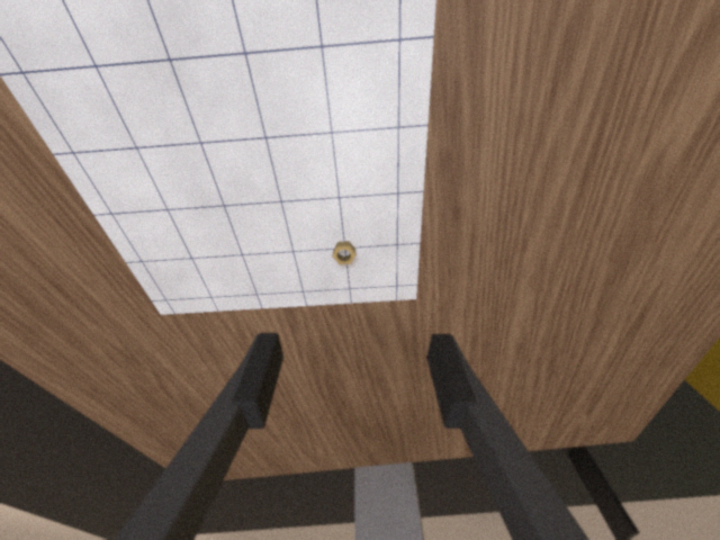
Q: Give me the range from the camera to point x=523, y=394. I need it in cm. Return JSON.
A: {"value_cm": 33.3}
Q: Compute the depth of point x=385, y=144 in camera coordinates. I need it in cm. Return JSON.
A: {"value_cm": 16.9}
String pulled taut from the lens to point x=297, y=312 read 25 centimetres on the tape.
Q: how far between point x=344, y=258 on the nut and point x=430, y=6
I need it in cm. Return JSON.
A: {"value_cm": 15.2}
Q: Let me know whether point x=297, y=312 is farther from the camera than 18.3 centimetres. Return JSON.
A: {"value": true}
